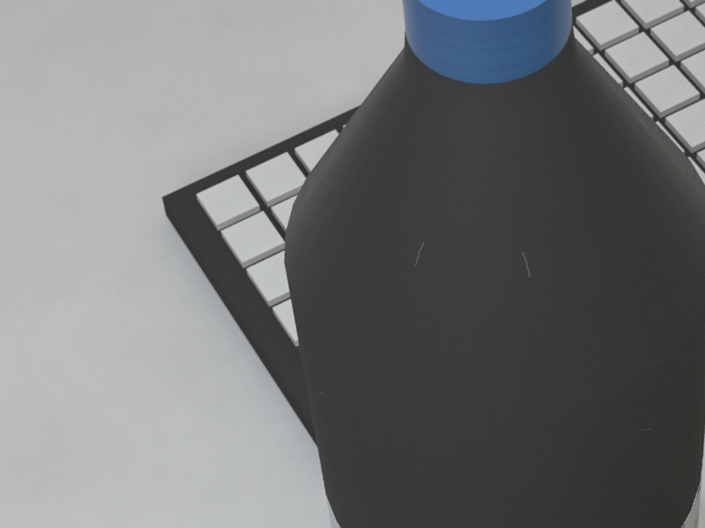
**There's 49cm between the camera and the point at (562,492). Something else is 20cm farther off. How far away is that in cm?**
69

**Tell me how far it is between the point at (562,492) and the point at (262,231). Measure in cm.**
34.1

